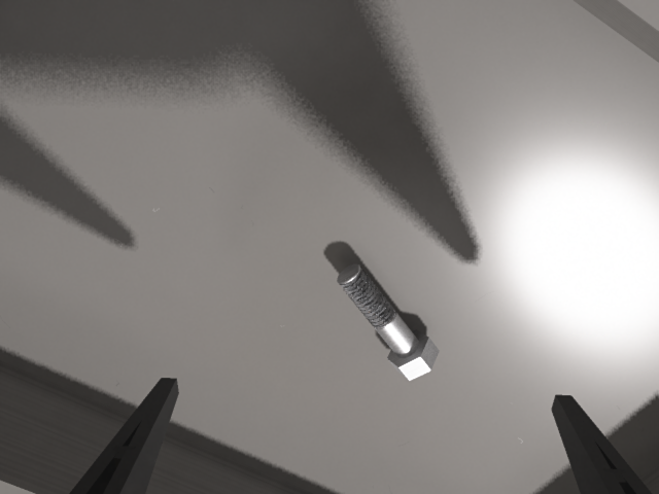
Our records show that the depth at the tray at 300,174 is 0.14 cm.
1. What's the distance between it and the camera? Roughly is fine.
About 0.14 meters, going by the photo. Is 0.14 cm a typo?
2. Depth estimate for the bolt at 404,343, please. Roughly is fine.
Somewhere near 0.16 meters.
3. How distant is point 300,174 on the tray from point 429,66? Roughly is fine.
The distance is about 0.04 meters.
